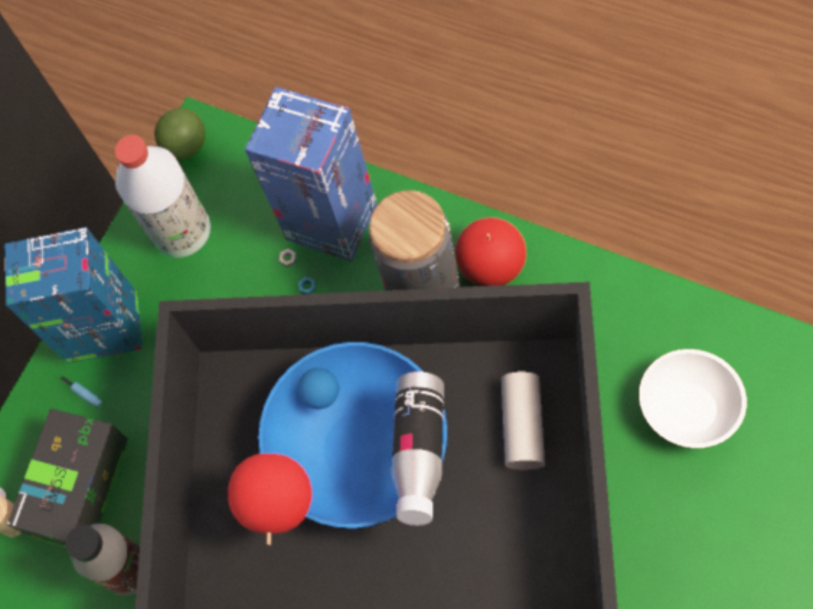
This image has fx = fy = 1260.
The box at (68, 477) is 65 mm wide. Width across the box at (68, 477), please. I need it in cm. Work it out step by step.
True span = 6.5 cm (given)
There's nothing to calculate: the width is 6.5 cm.
